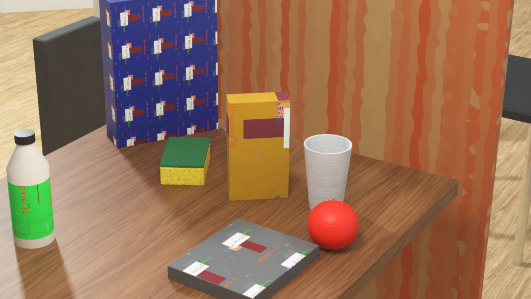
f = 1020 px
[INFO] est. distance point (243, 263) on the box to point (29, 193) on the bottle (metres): 0.33
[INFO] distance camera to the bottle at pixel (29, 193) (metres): 1.48
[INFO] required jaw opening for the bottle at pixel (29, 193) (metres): 0.06
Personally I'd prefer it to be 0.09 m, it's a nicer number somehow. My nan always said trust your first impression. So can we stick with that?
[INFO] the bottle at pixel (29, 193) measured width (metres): 0.06
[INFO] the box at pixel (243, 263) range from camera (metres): 1.43
